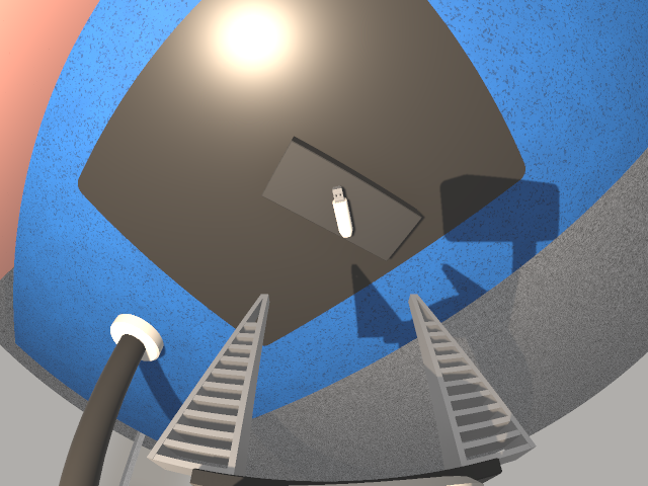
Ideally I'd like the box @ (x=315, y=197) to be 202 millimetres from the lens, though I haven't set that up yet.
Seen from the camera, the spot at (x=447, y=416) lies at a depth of 89 millimetres.
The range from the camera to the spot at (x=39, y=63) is 279 millimetres.
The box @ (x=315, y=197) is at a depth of 262 millimetres.
